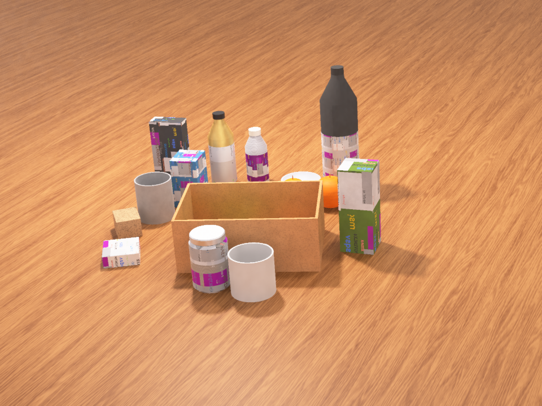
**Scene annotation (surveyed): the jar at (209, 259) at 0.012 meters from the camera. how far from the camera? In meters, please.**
About 1.93 meters, going by the photo. Is 0.012 meters a typo?

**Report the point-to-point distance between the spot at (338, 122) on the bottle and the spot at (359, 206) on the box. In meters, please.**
0.31 meters

